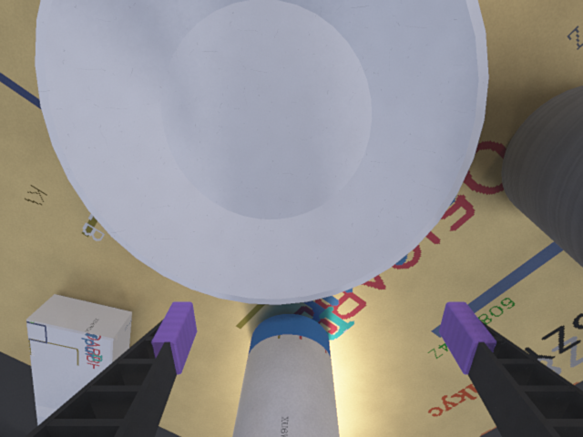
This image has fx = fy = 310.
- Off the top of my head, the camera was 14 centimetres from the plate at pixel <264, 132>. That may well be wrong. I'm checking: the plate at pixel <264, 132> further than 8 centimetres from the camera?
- yep
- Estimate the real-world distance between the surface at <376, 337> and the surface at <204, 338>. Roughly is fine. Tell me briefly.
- Somewhere around 10 centimetres.
